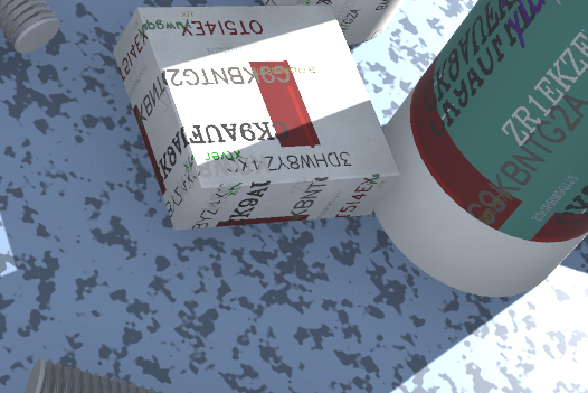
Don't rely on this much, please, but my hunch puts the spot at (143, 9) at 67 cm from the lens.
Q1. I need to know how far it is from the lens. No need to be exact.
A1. roughly 75 cm

